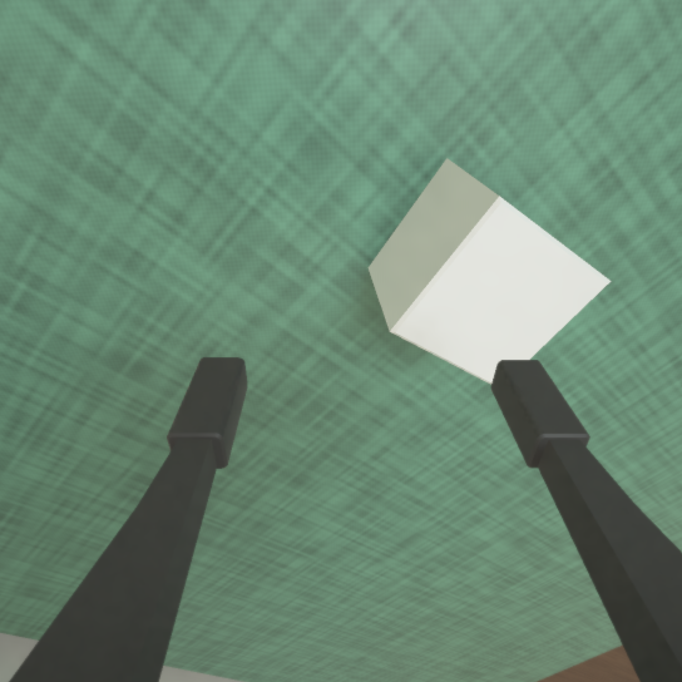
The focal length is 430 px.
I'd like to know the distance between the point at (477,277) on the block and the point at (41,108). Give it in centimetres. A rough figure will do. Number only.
17

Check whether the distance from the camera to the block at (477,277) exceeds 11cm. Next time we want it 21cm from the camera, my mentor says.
yep

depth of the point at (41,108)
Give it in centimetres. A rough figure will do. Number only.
16

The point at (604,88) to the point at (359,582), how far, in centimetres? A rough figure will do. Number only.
39

